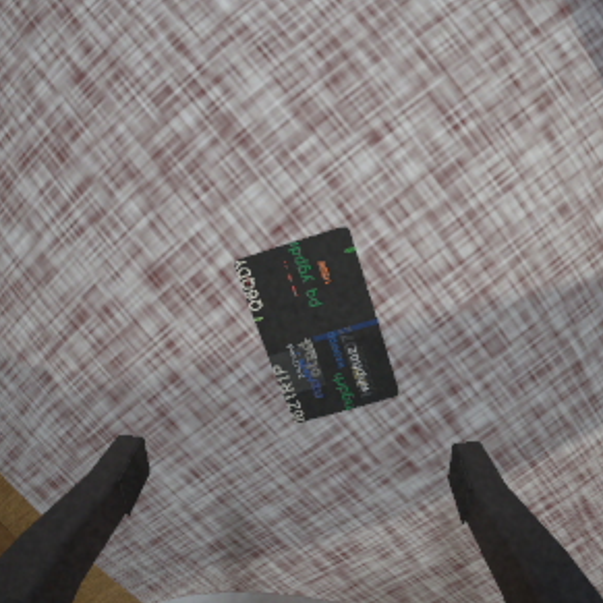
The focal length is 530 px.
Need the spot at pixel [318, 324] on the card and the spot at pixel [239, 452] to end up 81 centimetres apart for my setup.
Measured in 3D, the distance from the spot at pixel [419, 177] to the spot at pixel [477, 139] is 3.1 centimetres.
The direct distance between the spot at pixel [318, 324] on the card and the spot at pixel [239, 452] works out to 8.3 centimetres.
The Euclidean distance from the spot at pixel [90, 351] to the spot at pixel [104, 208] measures 7.4 centimetres.
